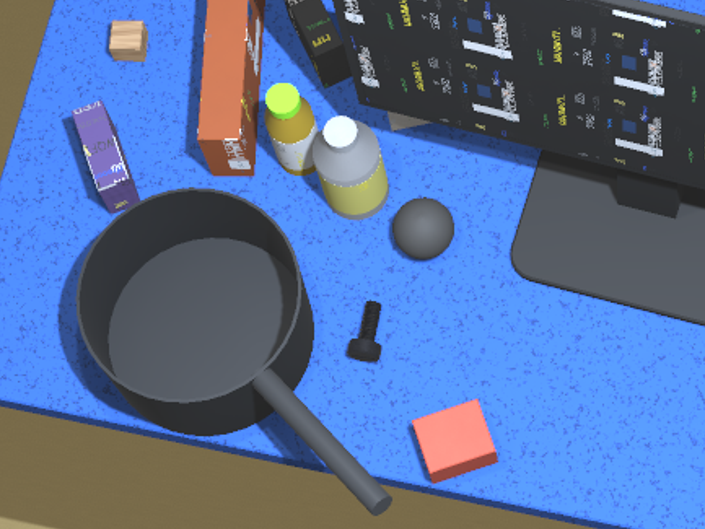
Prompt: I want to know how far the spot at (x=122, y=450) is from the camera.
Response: 10.4 ft

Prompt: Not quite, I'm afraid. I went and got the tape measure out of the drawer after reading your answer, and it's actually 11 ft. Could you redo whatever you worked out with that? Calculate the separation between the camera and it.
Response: 11 ft

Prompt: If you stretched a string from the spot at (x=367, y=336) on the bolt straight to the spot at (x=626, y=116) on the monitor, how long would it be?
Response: 1.2 ft

